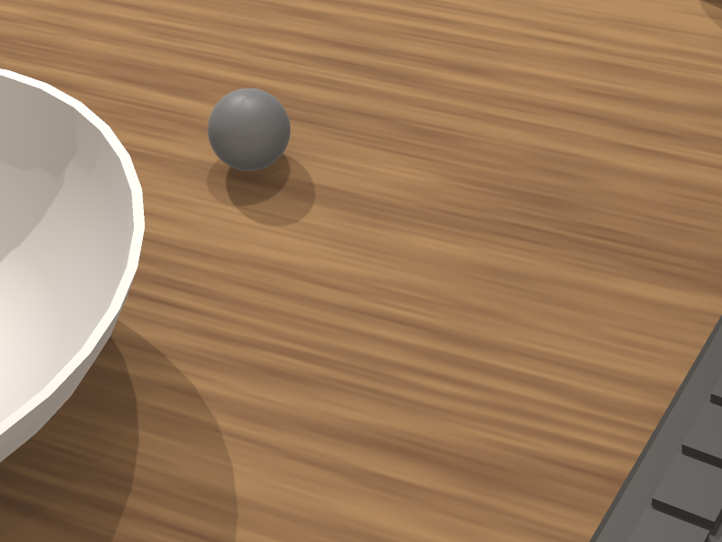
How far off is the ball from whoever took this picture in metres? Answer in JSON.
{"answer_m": 0.532}

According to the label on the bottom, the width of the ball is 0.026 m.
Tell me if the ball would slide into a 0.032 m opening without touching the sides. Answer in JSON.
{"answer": true}

